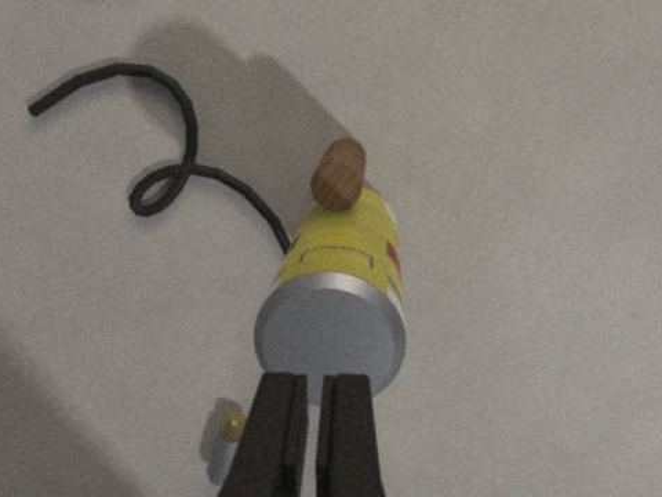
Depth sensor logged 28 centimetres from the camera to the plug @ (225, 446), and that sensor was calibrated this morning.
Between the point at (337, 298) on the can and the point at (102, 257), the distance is 17 centimetres.
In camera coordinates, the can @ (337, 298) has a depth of 14 centimetres.
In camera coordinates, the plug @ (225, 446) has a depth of 28 centimetres.
